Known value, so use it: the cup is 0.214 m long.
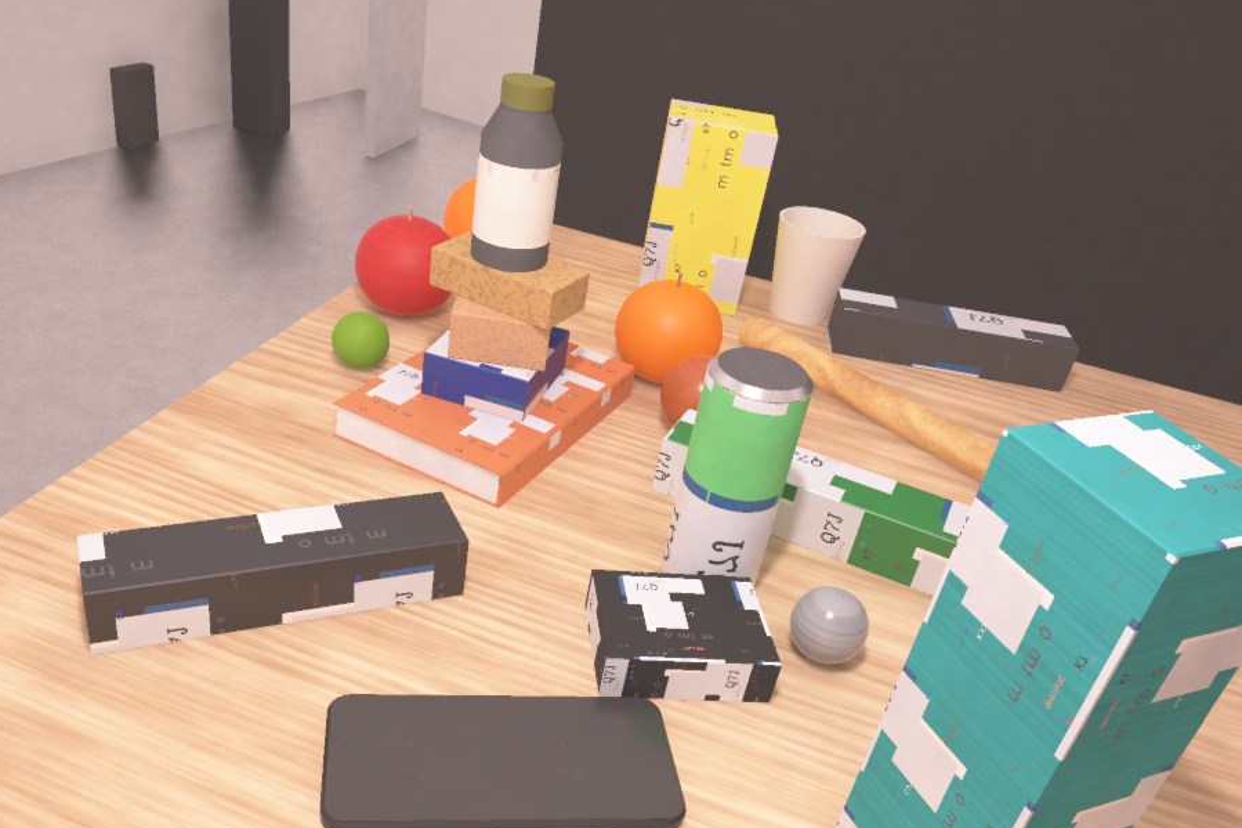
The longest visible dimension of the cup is 0.214 m.
